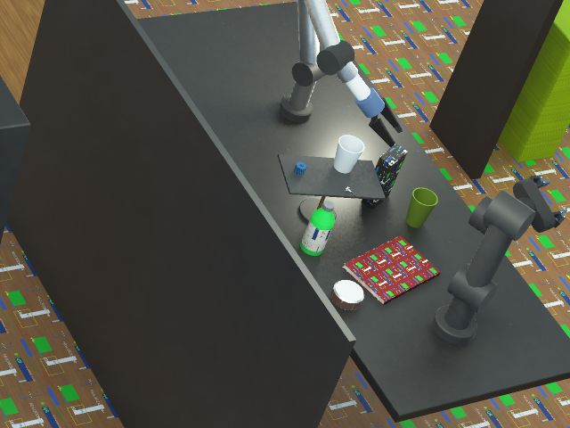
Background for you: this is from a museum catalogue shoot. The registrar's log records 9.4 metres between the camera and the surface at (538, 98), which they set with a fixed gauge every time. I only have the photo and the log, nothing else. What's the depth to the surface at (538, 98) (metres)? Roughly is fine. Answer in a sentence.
The camera sees the surface at (538, 98) at a depth of 9.4 metres.
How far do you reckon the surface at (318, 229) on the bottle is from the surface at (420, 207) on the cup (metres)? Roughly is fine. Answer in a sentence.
A straight line from the surface at (318, 229) on the bottle to the surface at (420, 207) on the cup would be 0.5 metres long.
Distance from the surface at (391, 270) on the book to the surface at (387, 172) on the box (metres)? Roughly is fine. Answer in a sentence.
As the crow flies, the surface at (387, 172) on the box to the surface at (391, 270) on the book is 0.4 metres.
